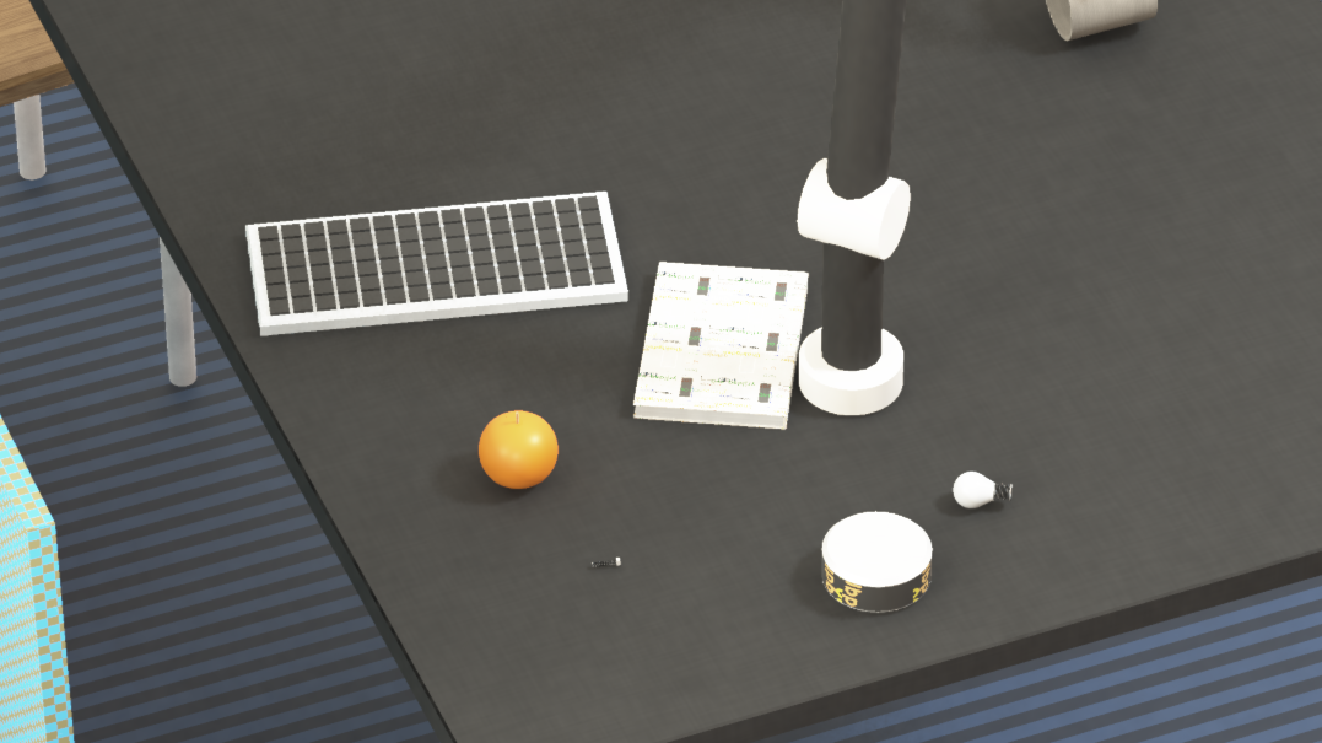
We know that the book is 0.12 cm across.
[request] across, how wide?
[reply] That 0.12 cm doesn't fit this picture. I'd estimate 0.12 m.
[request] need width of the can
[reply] approx. 0.08 m
